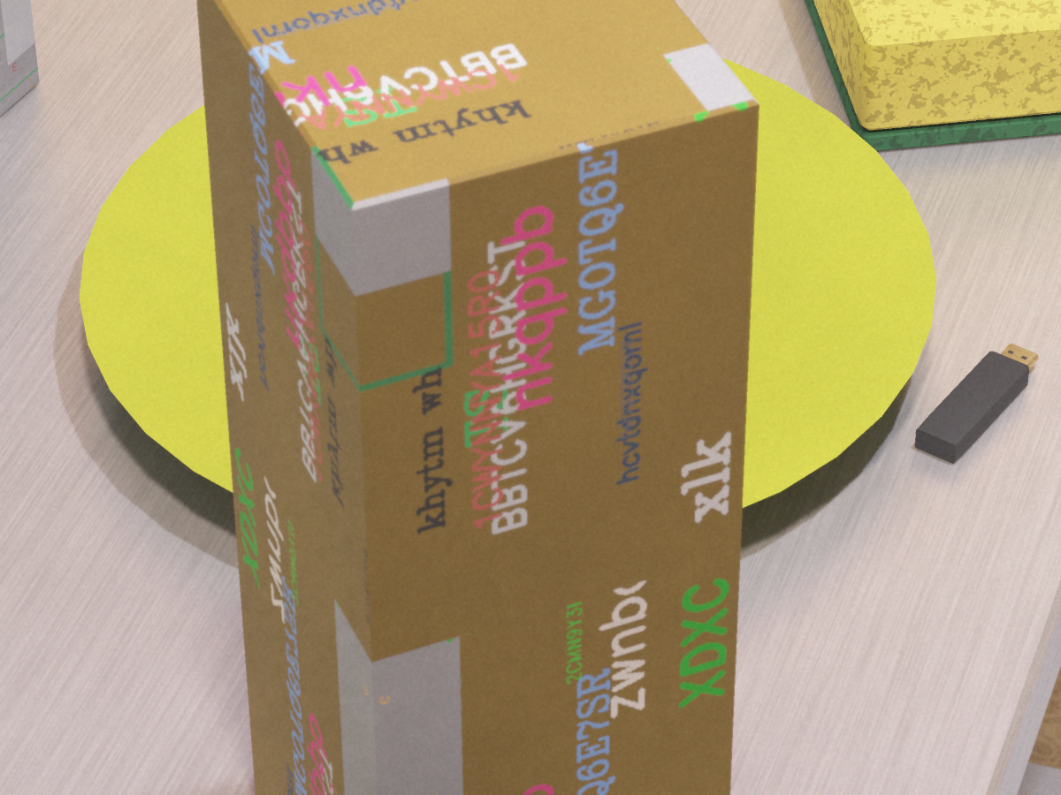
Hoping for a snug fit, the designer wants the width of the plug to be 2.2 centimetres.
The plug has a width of 1.2 centimetres.
